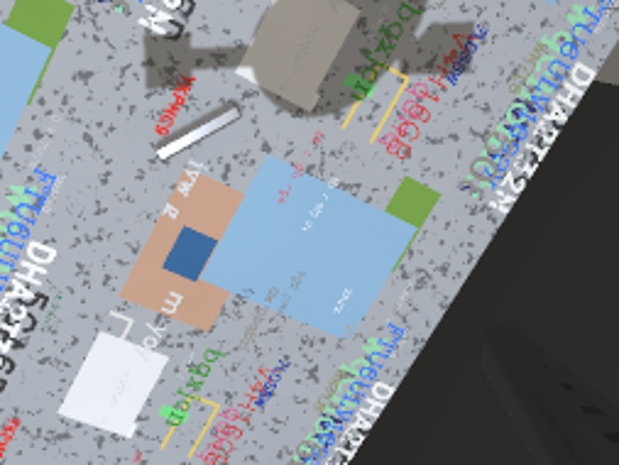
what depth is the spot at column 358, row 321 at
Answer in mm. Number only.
355

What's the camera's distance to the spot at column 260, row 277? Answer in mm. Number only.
329

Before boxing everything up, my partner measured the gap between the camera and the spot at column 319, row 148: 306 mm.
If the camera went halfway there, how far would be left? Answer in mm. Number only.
153

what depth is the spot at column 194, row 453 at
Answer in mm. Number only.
367

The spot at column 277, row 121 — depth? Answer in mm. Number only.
295

